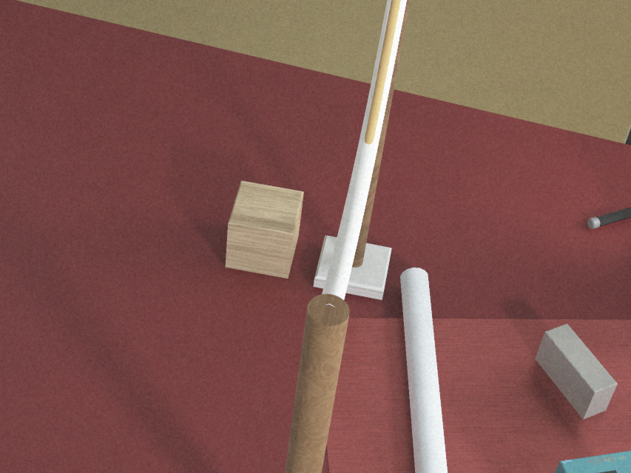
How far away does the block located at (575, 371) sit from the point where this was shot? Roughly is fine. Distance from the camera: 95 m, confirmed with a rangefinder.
That 95 m doesn't fit this picture. I'd estimate 95 cm.

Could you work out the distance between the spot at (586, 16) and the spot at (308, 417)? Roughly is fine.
256 cm

